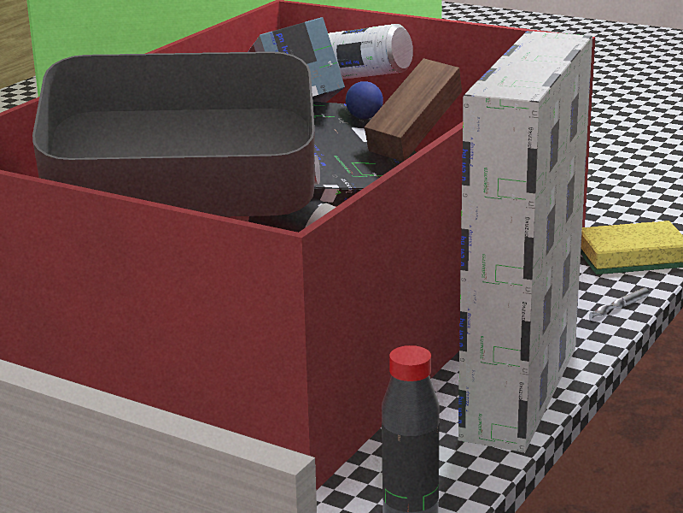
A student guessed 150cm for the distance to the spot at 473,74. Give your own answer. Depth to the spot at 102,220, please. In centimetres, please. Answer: about 107.4cm
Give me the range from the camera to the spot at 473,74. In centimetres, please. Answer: about 153.3cm
